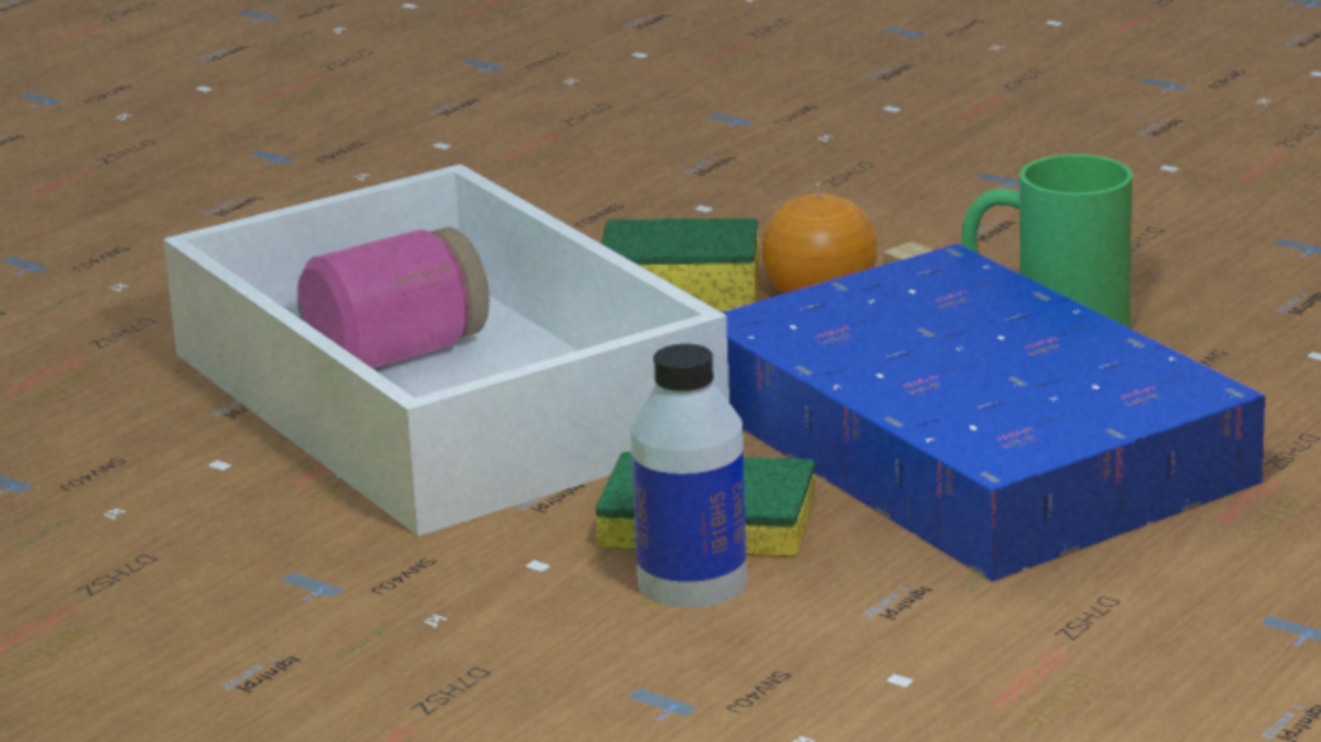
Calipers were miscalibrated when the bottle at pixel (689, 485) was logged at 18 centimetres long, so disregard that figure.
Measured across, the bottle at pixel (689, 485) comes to 6 centimetres.
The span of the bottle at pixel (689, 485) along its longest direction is 14 centimetres.
